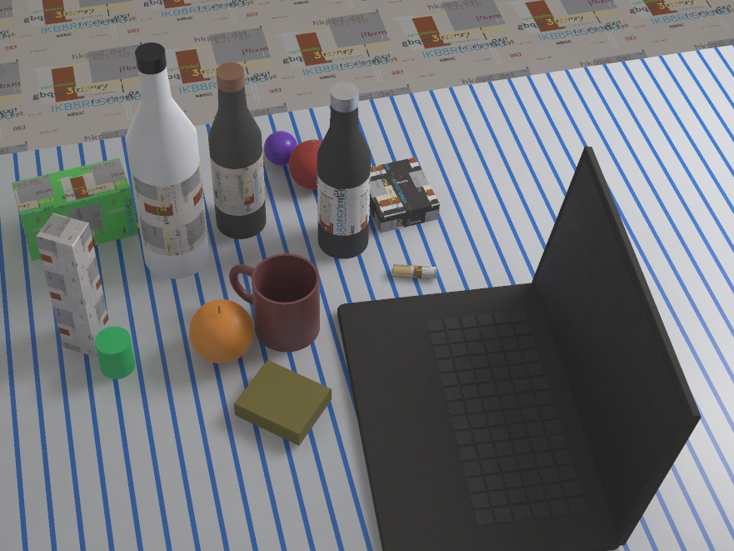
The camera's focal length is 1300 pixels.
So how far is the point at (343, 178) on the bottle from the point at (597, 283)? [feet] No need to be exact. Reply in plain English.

About 1 ft apart.

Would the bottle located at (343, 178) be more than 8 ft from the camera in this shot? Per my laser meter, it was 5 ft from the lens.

No

